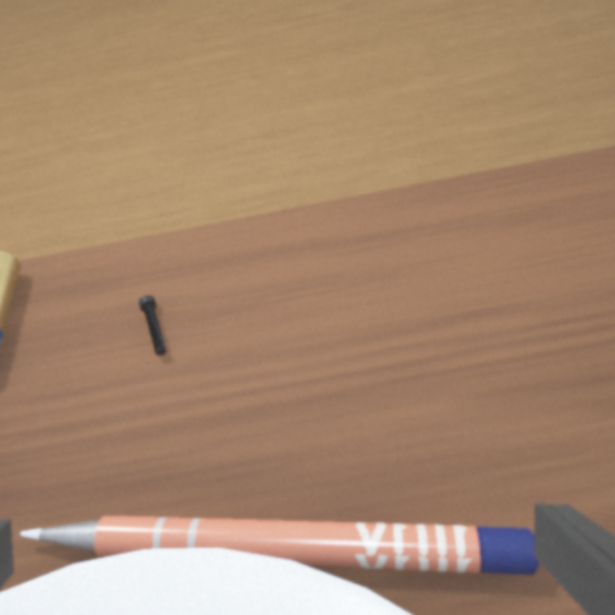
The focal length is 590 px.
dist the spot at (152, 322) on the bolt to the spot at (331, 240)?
0.074 m

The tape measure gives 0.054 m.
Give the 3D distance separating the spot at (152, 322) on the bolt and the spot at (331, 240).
0.054 m

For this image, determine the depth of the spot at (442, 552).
0.106 m

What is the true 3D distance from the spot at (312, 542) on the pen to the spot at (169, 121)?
1.146 m

